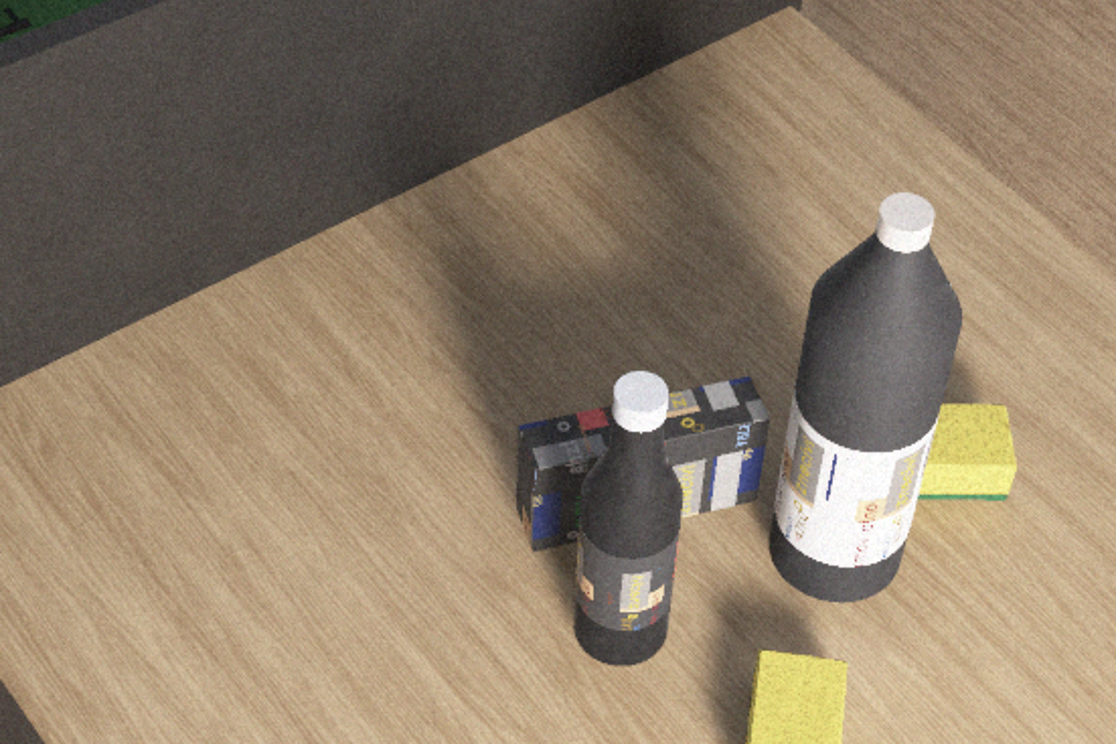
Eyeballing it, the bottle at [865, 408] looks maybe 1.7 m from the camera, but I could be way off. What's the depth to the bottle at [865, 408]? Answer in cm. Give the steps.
Actual size ≈ 8.4 cm
Edges: (797, 384), (939, 409)
Size in pixels = √((939 - 797)² + (409 - 384)²) = 144 px
Focal length ≈ 2130 px
Depth = focal length × actual size / size in pixels = 2130 × 8.4 / 144 = 124.2 cm
